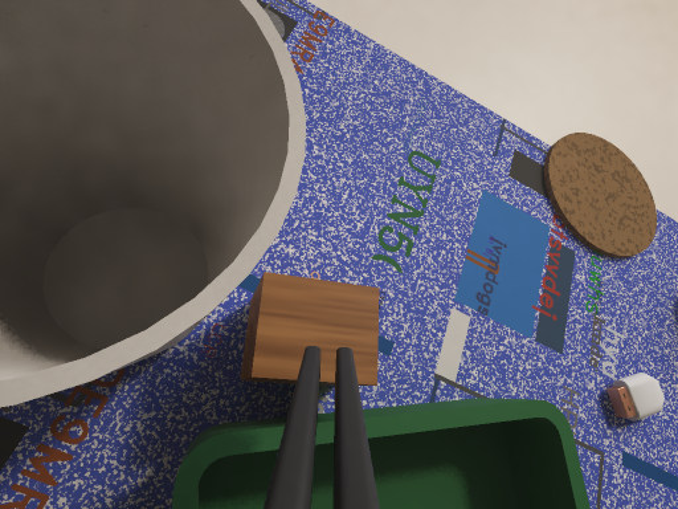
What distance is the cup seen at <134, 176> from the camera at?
Approximately 14.2 cm.
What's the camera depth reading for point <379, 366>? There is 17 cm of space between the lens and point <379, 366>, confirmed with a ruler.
17 cm.
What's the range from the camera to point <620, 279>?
Approximately 23.1 cm.
